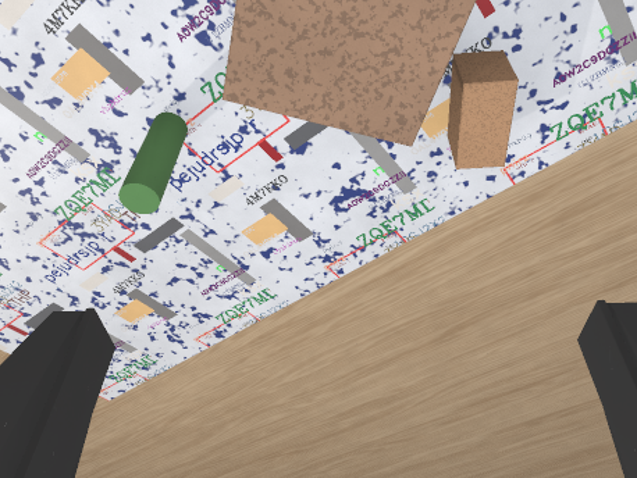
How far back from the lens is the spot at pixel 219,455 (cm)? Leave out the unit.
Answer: 221.2
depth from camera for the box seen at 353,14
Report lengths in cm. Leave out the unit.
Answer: 26.4
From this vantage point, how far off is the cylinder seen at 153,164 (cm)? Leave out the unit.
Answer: 33.8
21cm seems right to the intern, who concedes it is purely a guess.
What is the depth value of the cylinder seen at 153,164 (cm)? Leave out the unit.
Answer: 33.8
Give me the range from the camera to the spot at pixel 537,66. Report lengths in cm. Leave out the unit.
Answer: 34.7
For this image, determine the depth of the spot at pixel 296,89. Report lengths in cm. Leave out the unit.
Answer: 29.3
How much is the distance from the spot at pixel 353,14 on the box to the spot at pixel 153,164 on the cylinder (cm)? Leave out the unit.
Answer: 15.5
